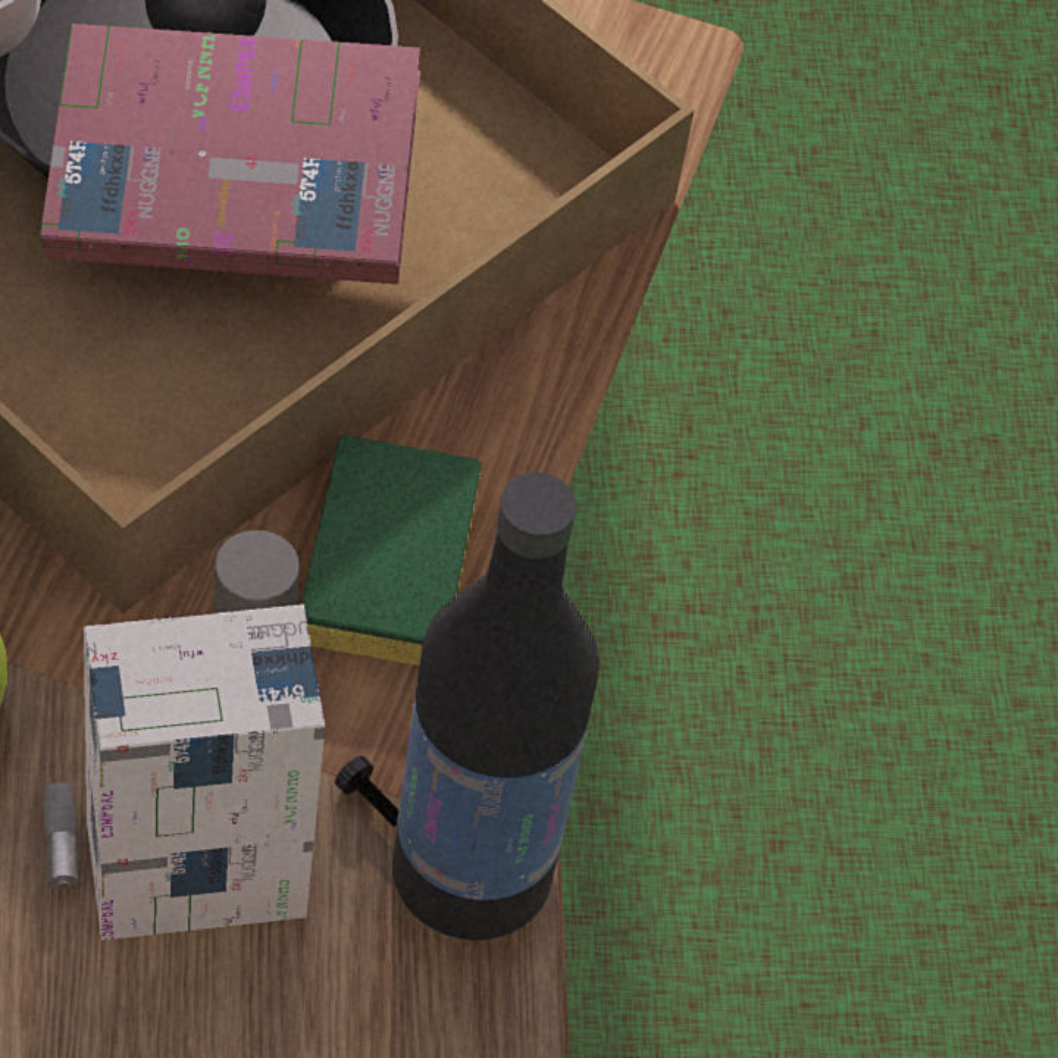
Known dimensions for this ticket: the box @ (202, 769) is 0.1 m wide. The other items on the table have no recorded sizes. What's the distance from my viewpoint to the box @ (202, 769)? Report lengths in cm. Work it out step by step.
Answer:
Actual span: about 10.0 cm (given)
Edges: (87, 784), (321, 760)
Span in pixels = sqrt((321 - 87)^2 + (784 - 760)^2) = 235 px
Focal length: about 3320 px
Depth = focal length * actual span / span in pixels = 3320 * 10.0 / 235 = 141.3 cm
